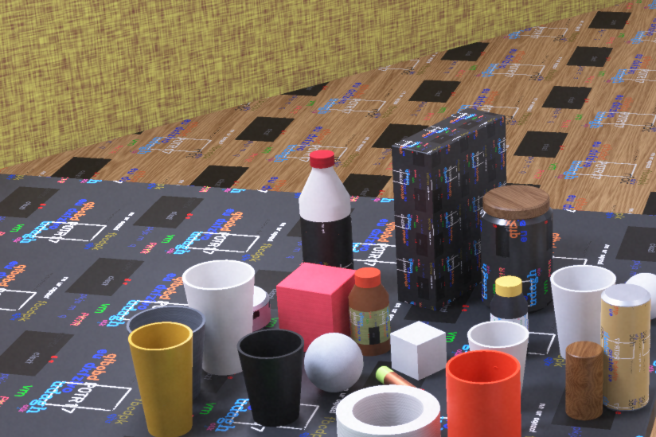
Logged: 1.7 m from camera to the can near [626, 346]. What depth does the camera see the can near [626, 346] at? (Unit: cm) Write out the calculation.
Distance from the camera ≈ 170.0 cm (your figure)
So the depth is 170.0 cm.
